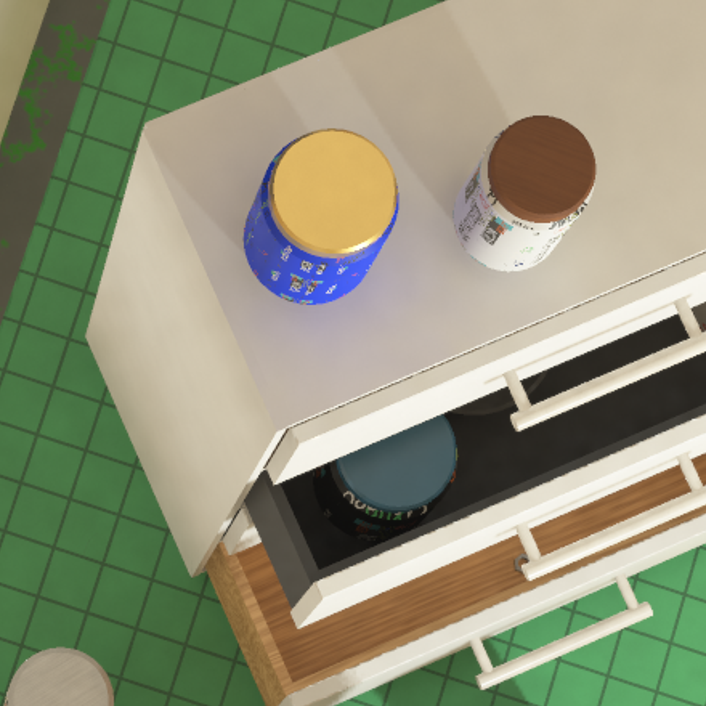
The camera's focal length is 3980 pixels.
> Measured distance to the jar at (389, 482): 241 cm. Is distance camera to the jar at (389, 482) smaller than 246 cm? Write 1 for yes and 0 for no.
1
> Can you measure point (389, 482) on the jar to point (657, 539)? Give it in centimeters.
35 cm
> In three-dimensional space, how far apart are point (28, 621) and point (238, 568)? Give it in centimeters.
I get 18 cm.
